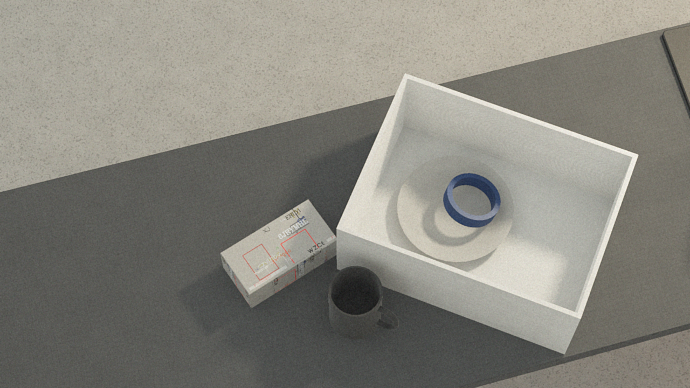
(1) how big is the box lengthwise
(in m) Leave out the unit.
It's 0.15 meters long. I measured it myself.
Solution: 0.15
